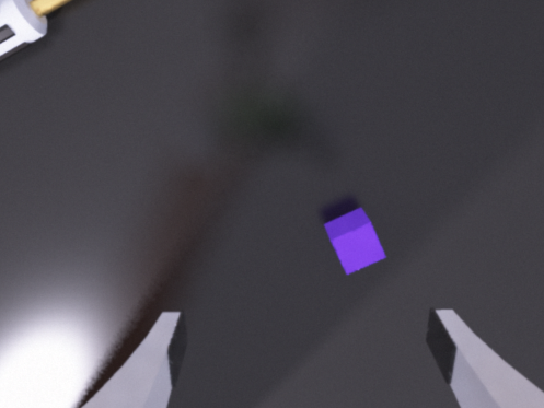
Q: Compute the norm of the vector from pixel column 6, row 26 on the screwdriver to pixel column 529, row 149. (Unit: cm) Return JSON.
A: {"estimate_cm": 24.9}
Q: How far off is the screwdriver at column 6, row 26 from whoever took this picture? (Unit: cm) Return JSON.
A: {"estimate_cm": 18.8}
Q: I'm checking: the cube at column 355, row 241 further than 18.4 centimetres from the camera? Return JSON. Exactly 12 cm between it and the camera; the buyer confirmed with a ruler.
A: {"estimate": false}
